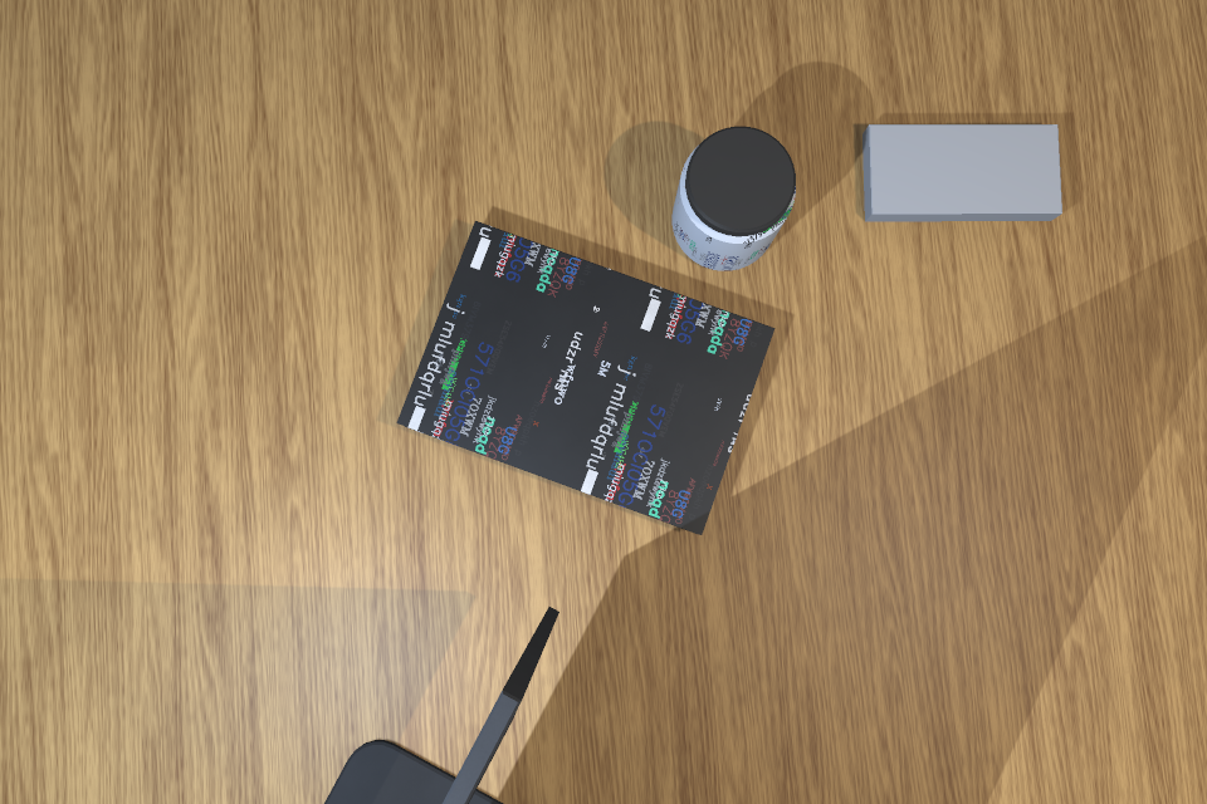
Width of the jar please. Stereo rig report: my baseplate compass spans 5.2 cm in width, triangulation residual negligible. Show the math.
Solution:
Depth ≈ 73.1 cm
Edge pixels: (682, 173), (783, 223)
Size in pixels = √((783 − 682)² + (223 − 173)²) = 113 px
Focal length ≈ 1040 px
Actual size = depth × size in pixels ÷ focal length = 73.1 × 113 ÷ 1040 = 7.9 cm
